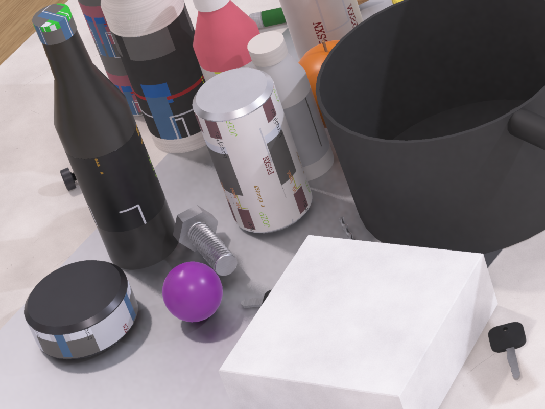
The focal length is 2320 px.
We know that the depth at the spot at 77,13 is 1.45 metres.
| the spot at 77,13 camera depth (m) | 1.45 |
